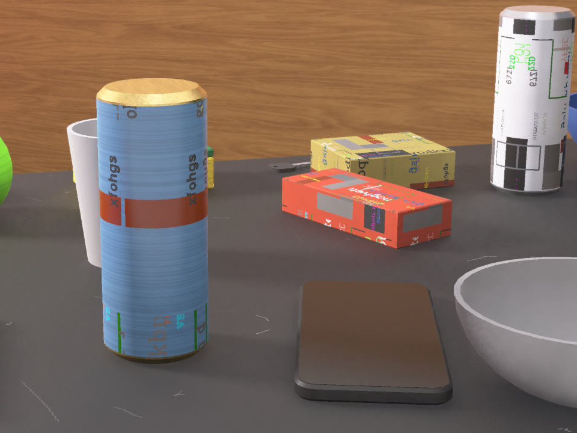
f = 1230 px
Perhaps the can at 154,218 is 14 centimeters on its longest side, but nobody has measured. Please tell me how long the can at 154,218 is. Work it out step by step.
Depth ~ 59.8 cm
Edges: (151, 78), (153, 363)
Size in pixels = sqrt((153 - 151)**2 + (363 - 78)**2) = 285 px
Actual size = depth * size in pixels / focal length = 59.8 * 285 / 1230 = 13.9 cm
